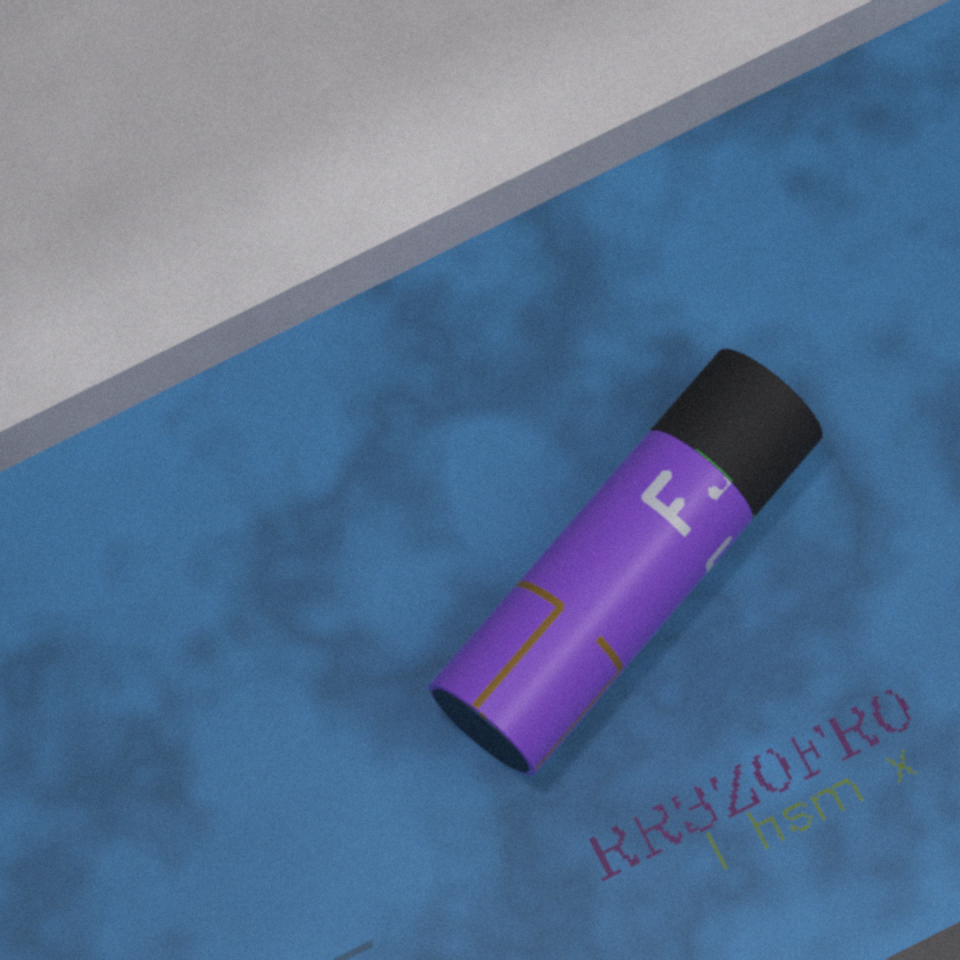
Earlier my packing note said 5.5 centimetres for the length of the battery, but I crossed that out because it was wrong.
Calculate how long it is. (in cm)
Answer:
7.2 centimetres
